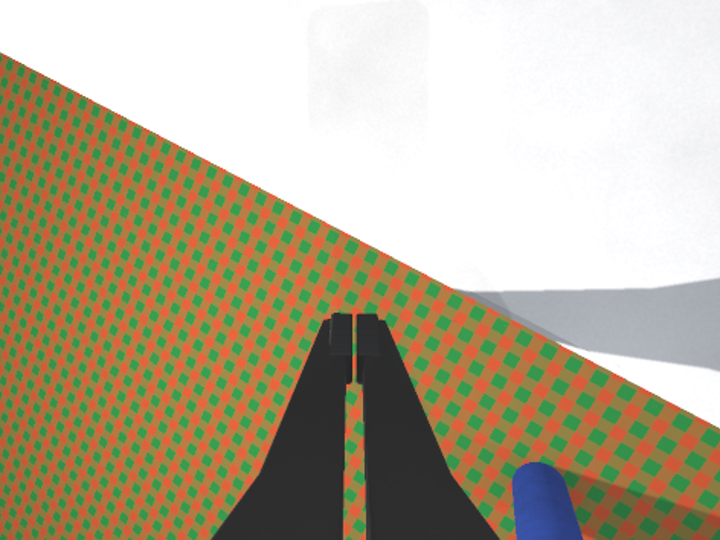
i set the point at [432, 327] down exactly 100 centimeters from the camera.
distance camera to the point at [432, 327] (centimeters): 100
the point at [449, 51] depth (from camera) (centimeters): 15
